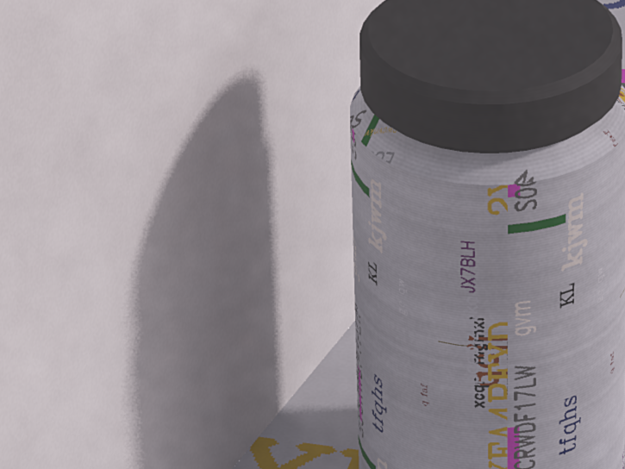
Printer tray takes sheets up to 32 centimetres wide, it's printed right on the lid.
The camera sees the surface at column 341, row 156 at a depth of 85.3 centimetres.
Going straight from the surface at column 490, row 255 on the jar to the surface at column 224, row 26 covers 7.7 centimetres.
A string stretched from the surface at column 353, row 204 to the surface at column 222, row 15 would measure 5 centimetres.
